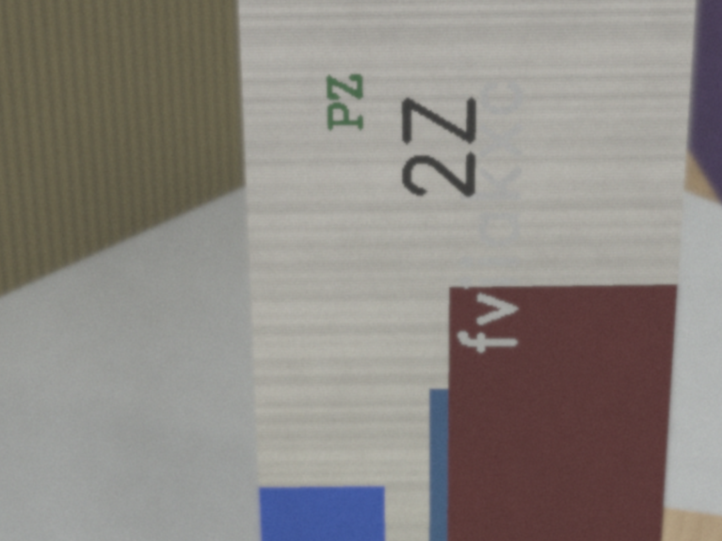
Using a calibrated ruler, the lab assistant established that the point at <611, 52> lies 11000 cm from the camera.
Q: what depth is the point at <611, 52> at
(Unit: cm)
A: Roughly 37 cm. The 11000 cm figure must have the wrong number or unit.
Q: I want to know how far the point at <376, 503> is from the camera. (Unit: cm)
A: It's about 41.4 cm away.
